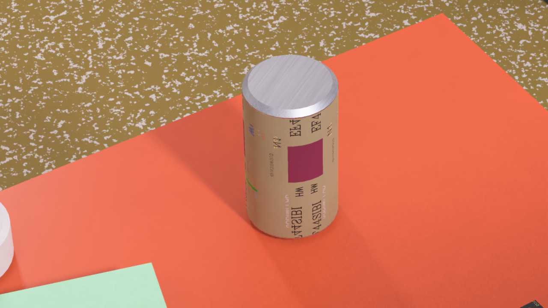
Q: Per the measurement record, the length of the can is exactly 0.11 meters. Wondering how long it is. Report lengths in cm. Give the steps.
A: Real size = 11.0 cm (given)
There's nothing to calculate: the length is 11.0 cm.
